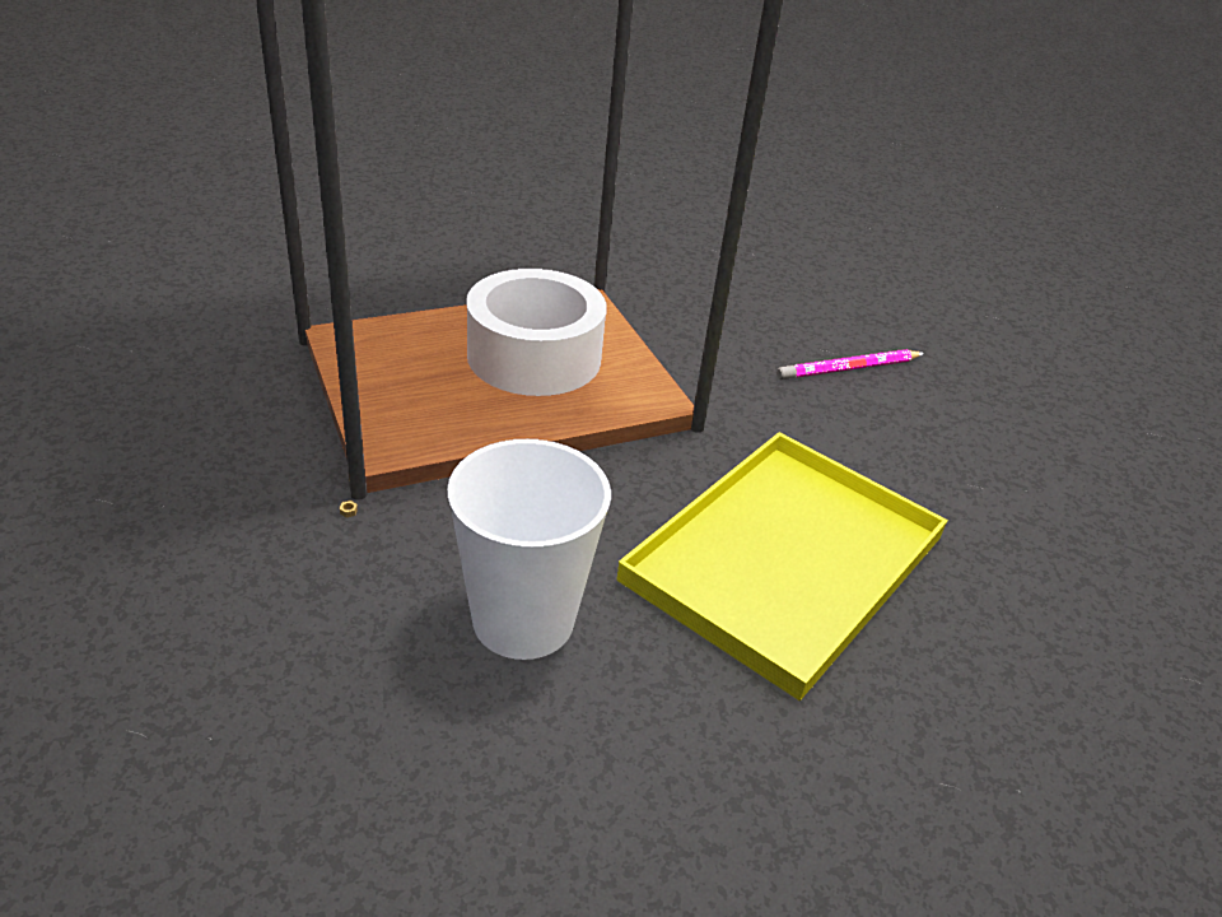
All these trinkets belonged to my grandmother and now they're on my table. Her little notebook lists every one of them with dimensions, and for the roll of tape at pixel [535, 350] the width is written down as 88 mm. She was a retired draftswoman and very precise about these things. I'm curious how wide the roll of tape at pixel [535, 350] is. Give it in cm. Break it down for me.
True span ≈ 8.8 cm (from the question)
So the width is 8.8 cm.
